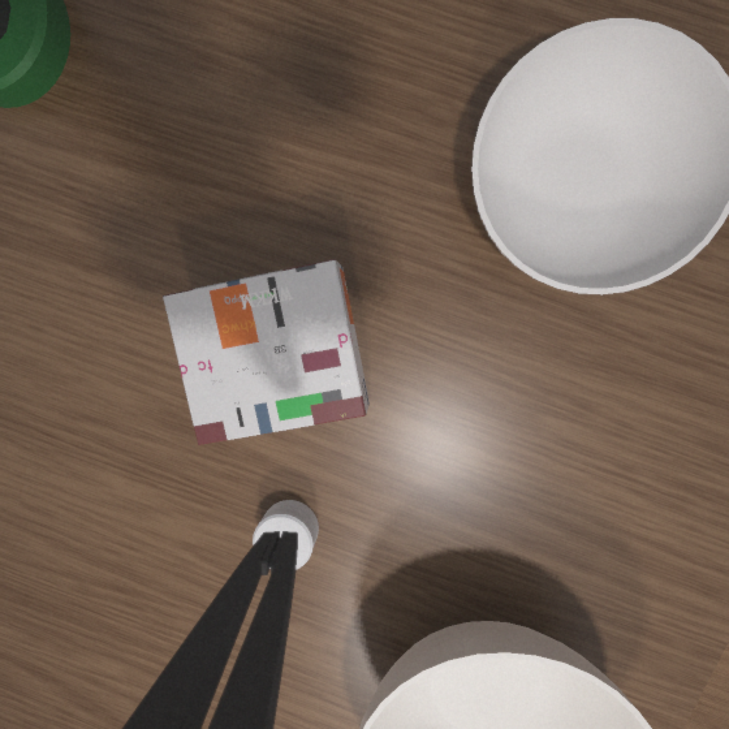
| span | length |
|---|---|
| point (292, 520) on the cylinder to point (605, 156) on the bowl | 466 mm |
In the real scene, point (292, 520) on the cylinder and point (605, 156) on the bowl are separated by 466 mm, point to point.
